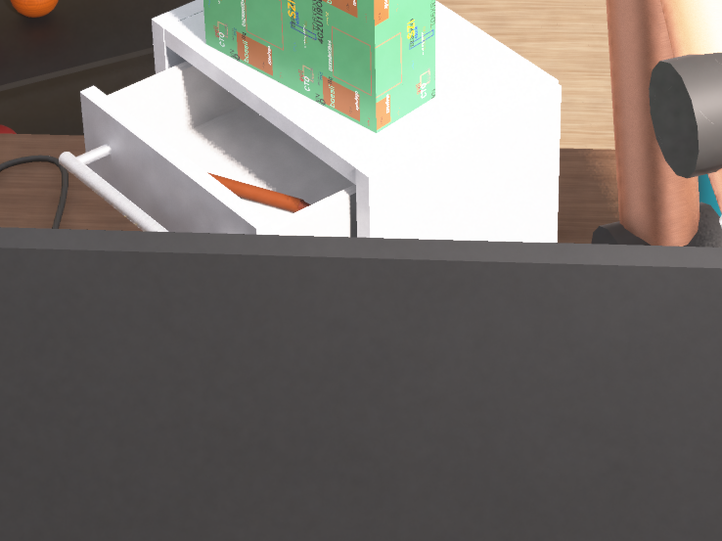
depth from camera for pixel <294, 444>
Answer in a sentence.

The camera sees pixel <294, 444> at a depth of 1.82 meters.

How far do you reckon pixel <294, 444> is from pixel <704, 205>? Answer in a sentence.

The vector from pixel <294, 444> to pixel <704, 205> has a length of 0.59 meters.

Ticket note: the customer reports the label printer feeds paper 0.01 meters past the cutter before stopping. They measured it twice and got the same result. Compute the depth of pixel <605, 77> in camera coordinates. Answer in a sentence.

Pixel <605, 77> has a depth from the camera of 4.22 meters.

